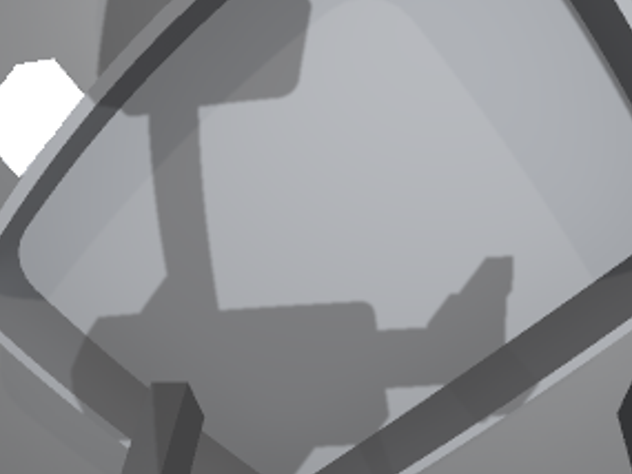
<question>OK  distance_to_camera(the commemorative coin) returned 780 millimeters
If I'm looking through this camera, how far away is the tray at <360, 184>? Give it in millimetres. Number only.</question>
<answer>187</answer>
